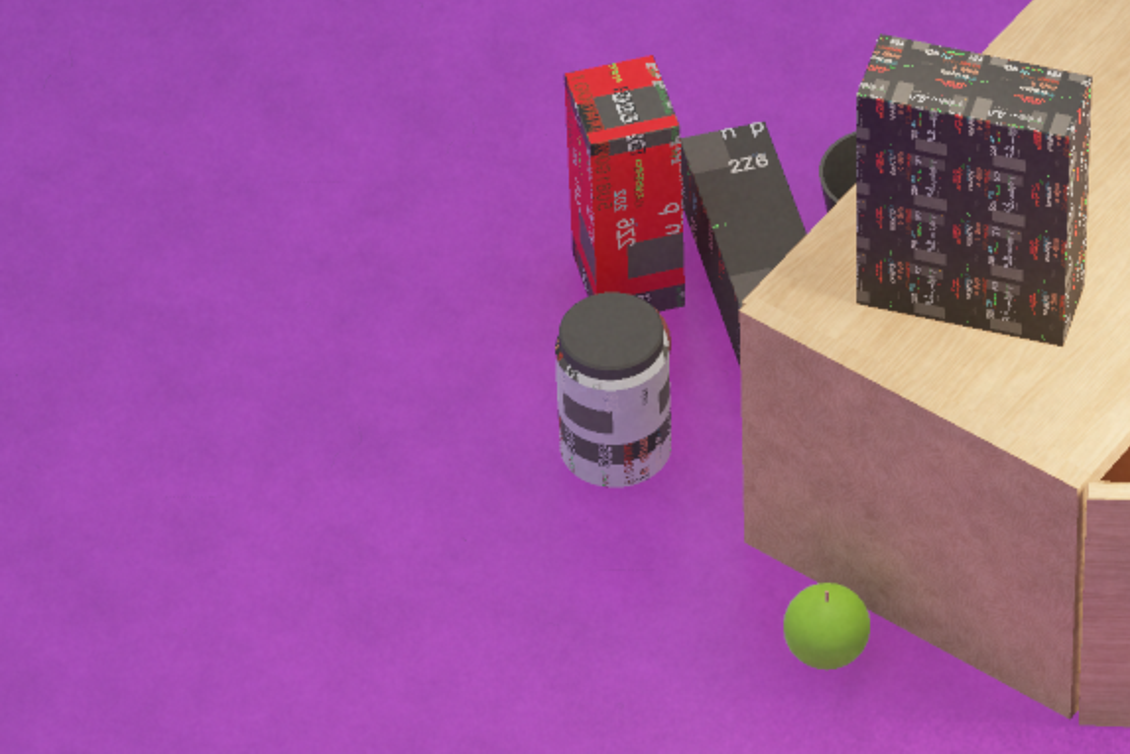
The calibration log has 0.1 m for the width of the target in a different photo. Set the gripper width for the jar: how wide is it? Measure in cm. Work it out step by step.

Depth ≈ 474.1 cm
Opposite edges: (558, 392), (669, 388)
Span in pixels = √((669 - 558)² + (392 - 388)²) = 111 px
Focal length ≈ 6580 px
Physical span = depth · span in pixels / focal length = 474.1 · 111 / 6580 = 8.0 cm
